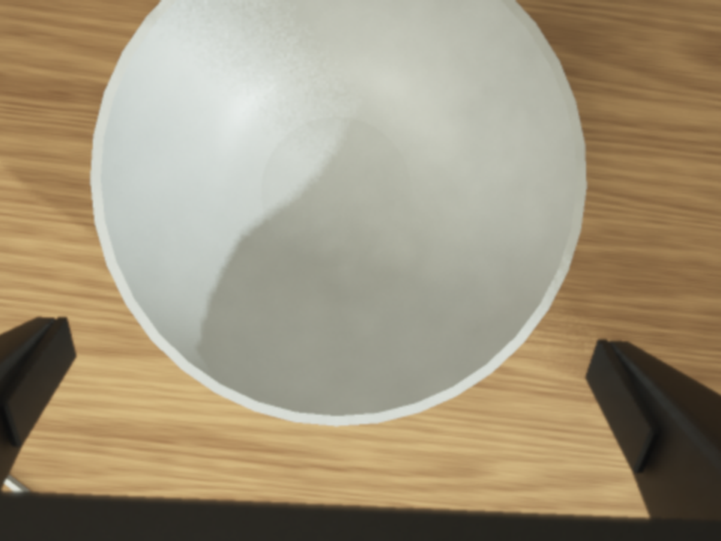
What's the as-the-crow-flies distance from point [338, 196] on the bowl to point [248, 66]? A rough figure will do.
About 6 centimetres
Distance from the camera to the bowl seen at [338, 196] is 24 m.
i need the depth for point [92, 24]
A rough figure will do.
About 23 centimetres
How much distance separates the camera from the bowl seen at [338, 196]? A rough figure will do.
Roughly 24 centimetres. The 24 m figure must have the wrong number or unit.
